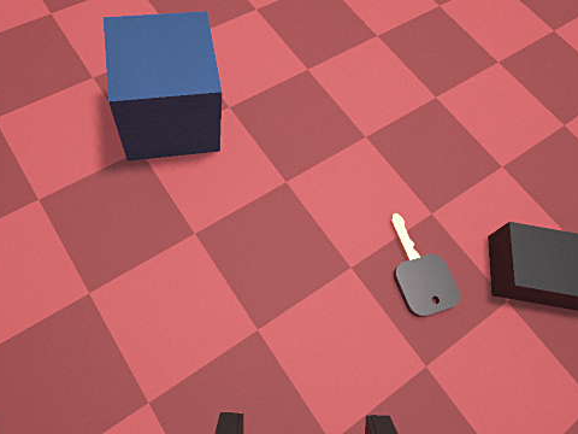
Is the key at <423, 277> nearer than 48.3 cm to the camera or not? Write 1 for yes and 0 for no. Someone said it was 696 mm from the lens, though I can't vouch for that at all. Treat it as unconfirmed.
1
